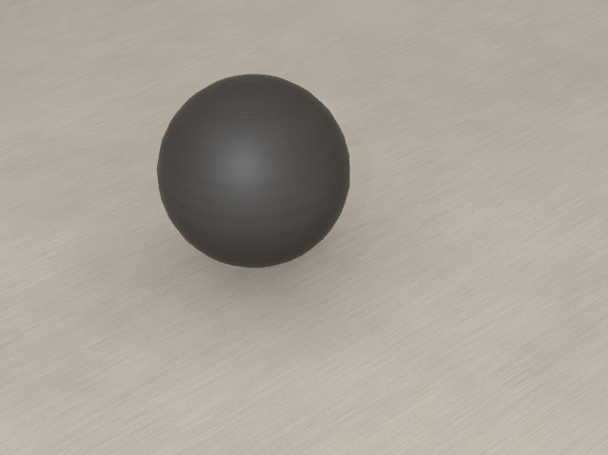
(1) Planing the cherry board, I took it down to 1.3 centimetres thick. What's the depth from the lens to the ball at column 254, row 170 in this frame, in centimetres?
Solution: approx. 36.8 centimetres
